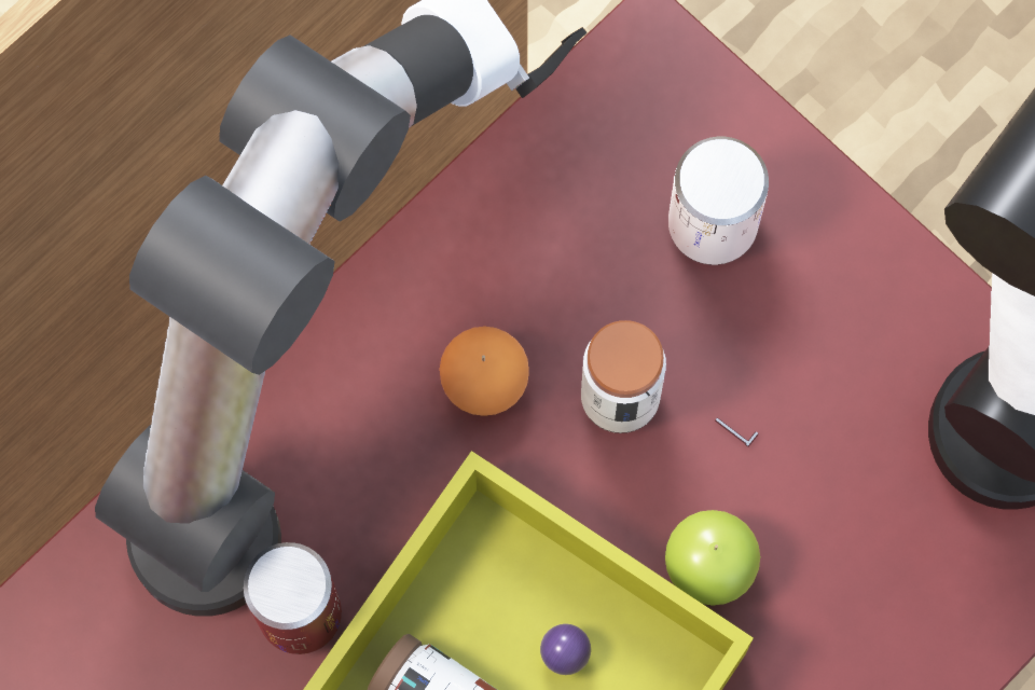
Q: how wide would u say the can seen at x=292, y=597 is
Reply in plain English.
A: The physical width of the can seen at x=292, y=597 comes out to 0.06 meters.
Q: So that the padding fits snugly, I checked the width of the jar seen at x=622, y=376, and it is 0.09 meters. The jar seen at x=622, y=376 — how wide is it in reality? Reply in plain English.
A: The jar seen at x=622, y=376 measures 0.09 meters across.
